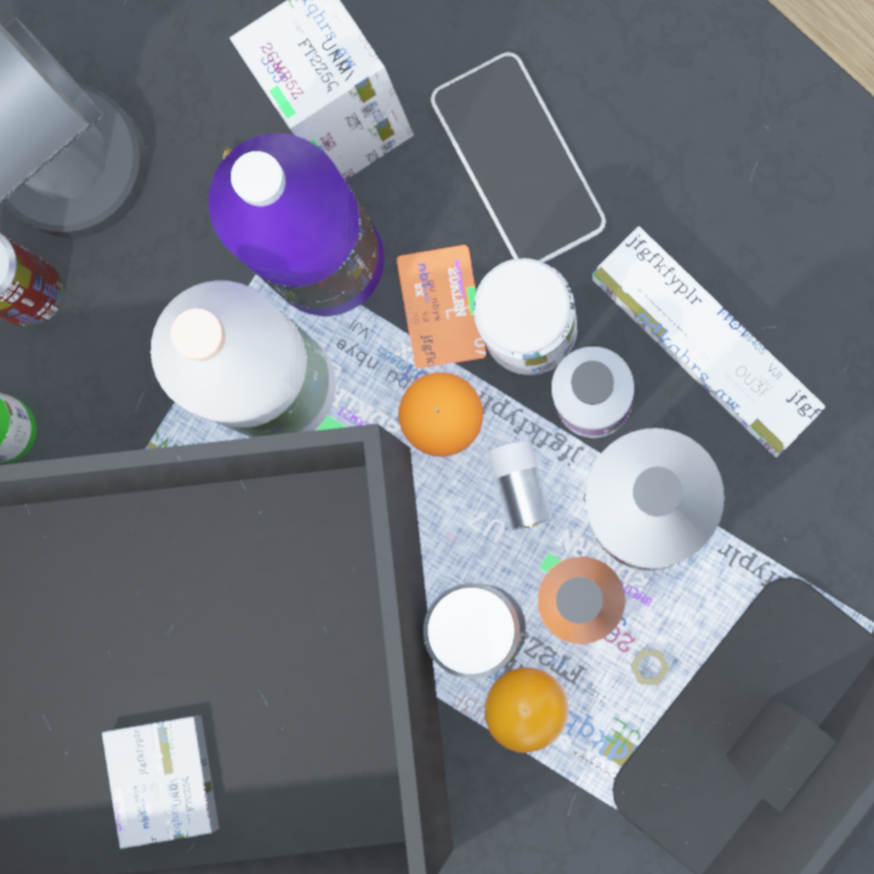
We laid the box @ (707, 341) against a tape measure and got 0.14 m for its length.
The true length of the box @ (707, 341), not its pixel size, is 0.14 m.
